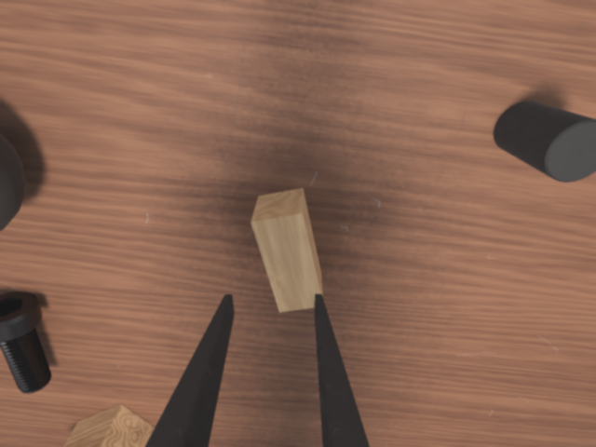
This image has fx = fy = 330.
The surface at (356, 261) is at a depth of 20 cm.
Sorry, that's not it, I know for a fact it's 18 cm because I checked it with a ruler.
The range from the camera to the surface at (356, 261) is 18 cm.
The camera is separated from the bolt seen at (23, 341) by 19 cm.
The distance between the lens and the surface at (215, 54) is 13 cm.
